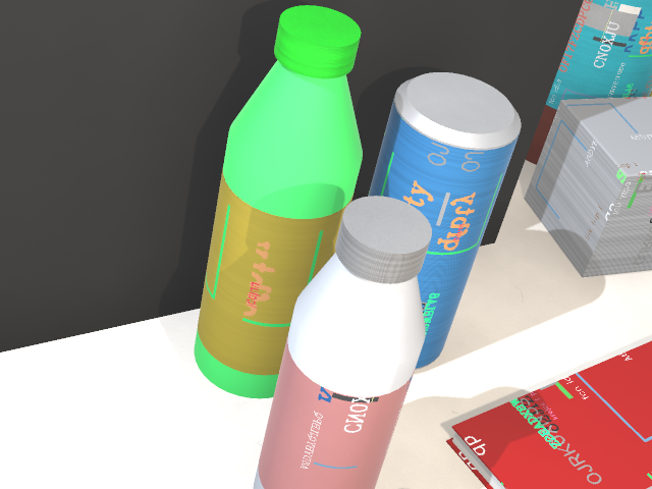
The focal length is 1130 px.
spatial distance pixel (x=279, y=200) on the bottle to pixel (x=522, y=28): 16.2 cm.
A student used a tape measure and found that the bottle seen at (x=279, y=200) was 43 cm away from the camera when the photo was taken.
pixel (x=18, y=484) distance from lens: 44.1 cm.
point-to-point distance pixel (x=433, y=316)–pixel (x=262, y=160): 12.5 cm.
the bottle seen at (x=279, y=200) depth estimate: 43 cm.
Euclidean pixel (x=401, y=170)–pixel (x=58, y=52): 14.4 cm.
